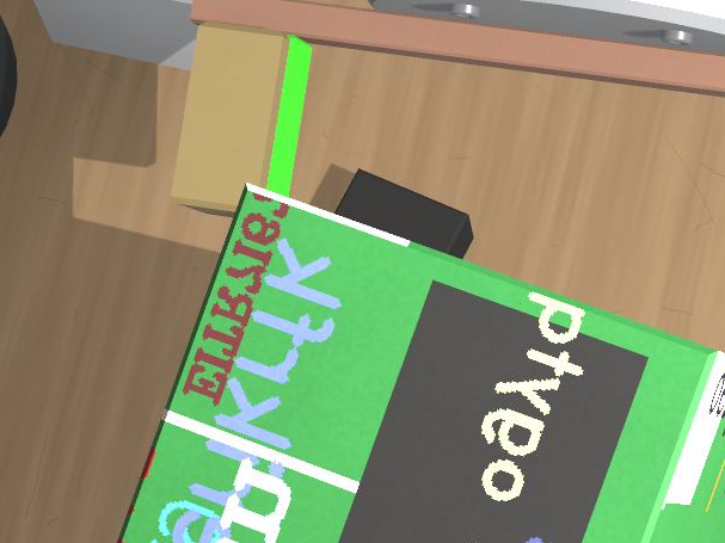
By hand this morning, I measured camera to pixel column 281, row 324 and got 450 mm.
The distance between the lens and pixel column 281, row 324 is 450 mm.
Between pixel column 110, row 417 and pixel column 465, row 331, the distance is 557 mm.
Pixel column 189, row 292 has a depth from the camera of 1005 mm.
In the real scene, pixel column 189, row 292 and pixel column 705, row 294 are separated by 161 mm, point to point.
